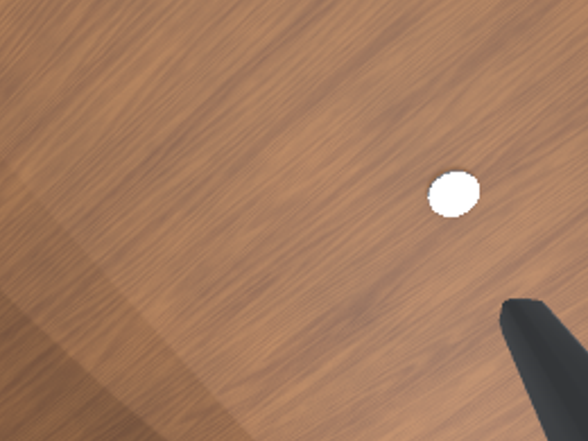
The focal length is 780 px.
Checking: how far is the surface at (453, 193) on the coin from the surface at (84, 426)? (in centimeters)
22.4
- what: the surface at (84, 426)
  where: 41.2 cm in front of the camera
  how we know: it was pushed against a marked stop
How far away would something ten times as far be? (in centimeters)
412
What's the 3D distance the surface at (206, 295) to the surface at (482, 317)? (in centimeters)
13.6
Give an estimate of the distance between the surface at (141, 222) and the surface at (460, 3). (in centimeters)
16.5
